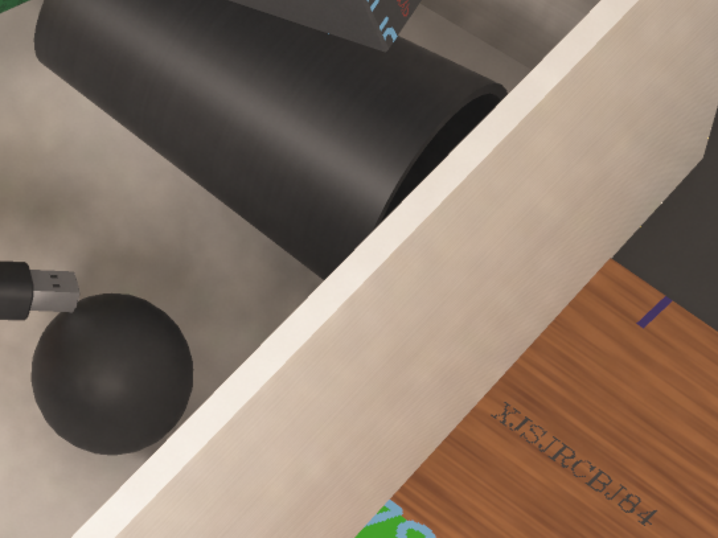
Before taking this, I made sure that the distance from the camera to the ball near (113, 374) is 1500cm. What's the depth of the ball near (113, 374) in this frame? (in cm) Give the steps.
1500cm can't be right, so I'll go by the picture.
Real size ~ 3.9 cm
Edges: (32, 374), (192, 374)
Apparent size = 192 - 32 = 160 px
Focal length ~ 3740 px
Depth = focal length * real size / apparent size = 3740 * 3.9 / 160 = 91.2 cm
